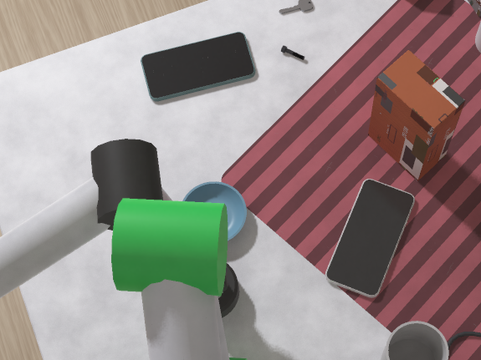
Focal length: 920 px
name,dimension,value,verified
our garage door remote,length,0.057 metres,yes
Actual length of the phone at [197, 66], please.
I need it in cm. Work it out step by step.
Depth ≈ 130.4 cm
Edge pixels: (145, 79), (250, 53)
Size in pixels = √((250 − 145)² + (79 − 53)²) = 108 px
Actual size = depth × size in pixels / focal length = 130.4 × 108 / 920 = 15.3 cm
